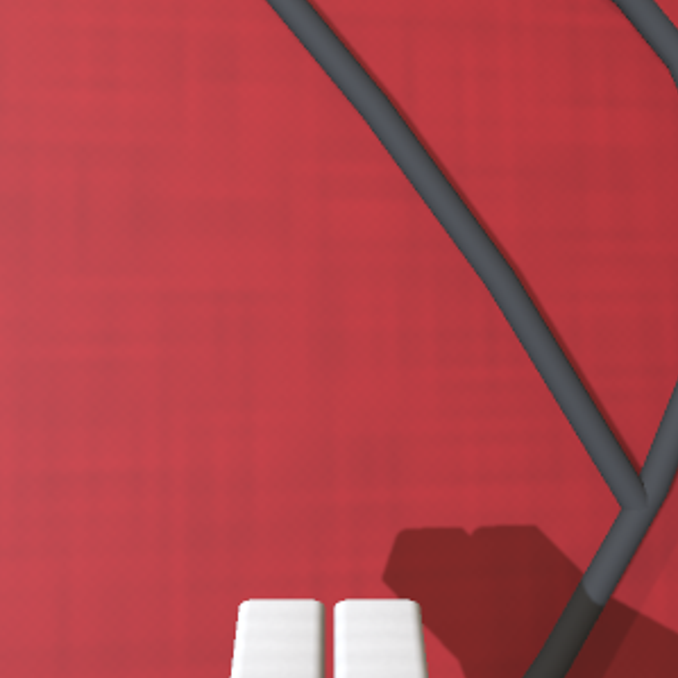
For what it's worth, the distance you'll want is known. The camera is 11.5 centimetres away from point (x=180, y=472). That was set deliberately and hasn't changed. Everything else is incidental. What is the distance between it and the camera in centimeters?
11.5 centimetres
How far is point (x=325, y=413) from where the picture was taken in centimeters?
11.9 centimetres
